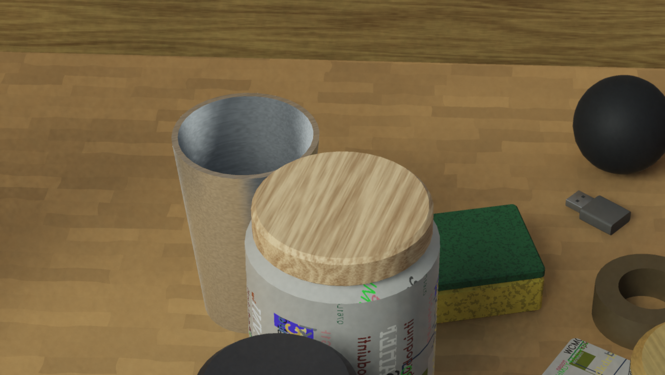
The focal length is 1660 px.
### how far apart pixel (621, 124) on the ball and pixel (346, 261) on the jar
298 mm.

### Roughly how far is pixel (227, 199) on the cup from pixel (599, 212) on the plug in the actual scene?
237 mm.

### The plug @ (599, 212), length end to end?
35 mm.

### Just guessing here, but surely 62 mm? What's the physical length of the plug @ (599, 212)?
35 mm.

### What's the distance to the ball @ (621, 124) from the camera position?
923 mm.

